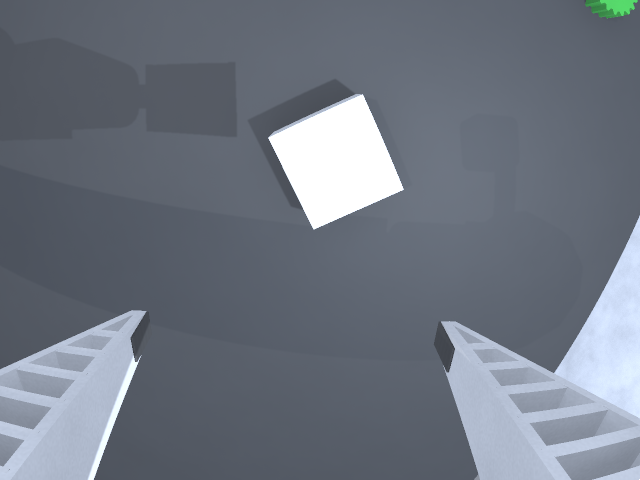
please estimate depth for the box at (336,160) 10.1 inches
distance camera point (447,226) 12.3 inches
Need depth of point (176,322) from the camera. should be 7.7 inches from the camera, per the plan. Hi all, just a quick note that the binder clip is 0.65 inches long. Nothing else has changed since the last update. 13.2 inches
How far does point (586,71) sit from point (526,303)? 7.9 inches
